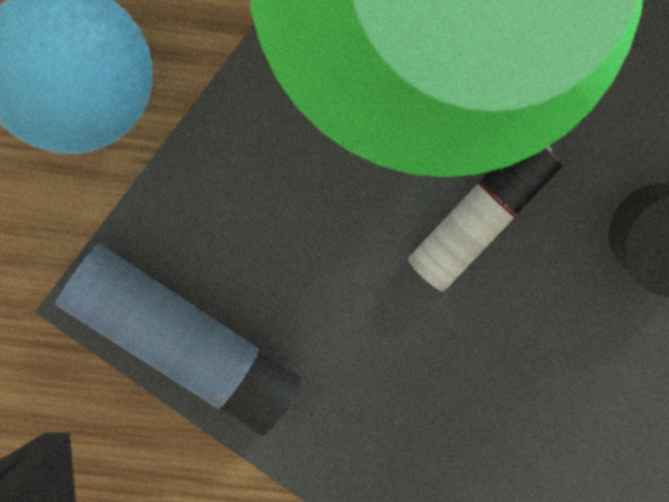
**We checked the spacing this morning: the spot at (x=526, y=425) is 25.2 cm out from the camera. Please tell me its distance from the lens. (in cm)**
25.2

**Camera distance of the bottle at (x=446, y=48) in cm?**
8.3

